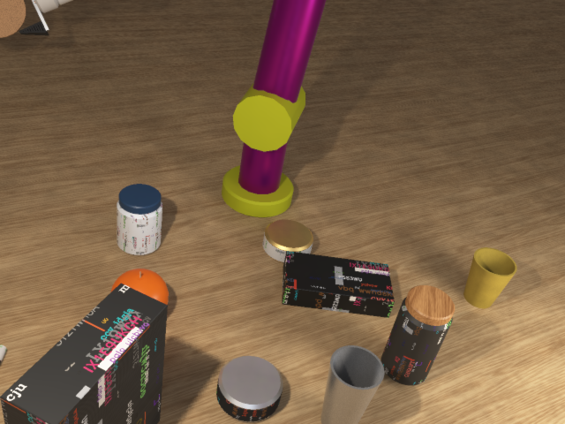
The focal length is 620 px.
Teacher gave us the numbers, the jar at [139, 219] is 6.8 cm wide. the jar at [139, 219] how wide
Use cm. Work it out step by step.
Real size ≈ 6.8 cm, as given
There's nothing to calculate: the width is 6.8 cm.
